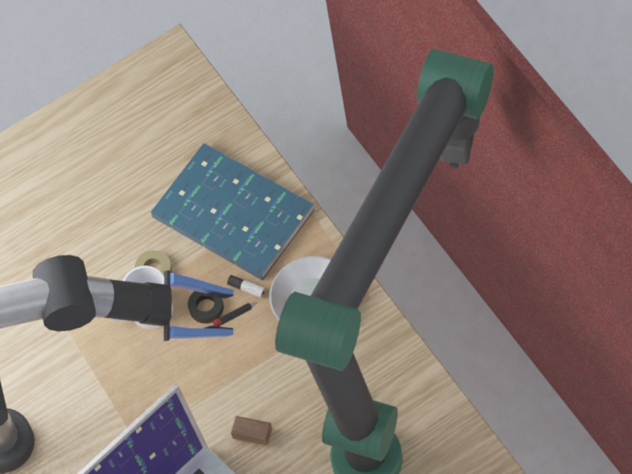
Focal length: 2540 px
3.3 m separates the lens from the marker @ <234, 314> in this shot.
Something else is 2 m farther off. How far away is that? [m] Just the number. 5.3
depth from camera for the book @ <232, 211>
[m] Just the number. 3.58
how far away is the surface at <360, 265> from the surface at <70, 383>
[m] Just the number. 0.68
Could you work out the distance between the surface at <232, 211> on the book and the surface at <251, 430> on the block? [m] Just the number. 0.34
